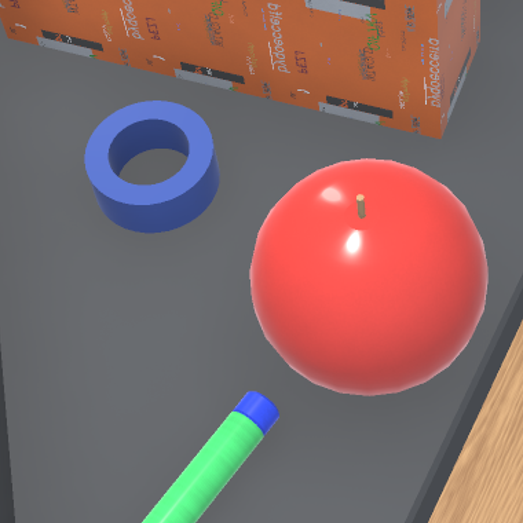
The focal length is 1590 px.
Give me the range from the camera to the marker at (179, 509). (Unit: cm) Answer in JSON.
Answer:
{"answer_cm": 54.4}
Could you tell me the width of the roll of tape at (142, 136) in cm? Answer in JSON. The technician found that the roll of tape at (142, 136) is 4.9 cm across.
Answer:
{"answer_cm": 4.9}
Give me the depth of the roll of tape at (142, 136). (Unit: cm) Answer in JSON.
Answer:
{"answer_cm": 63}
